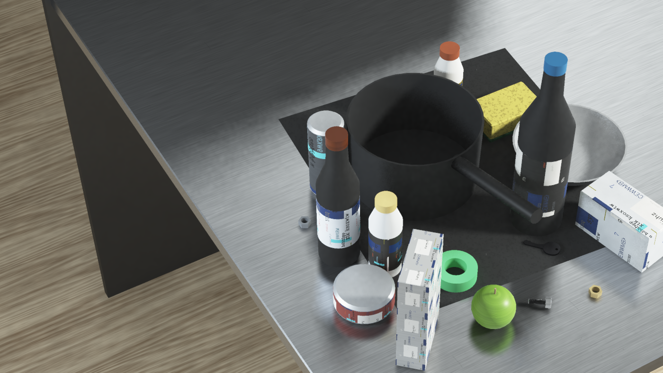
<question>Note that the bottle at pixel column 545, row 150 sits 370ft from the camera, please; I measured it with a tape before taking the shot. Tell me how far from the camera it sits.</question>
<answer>It looks closer to 6ft, so I'd double-check that 370ft.</answer>
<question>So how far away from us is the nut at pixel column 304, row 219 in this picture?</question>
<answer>About 6.5ft.</answer>
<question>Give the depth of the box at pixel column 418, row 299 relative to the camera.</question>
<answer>About 5.5ft.</answer>
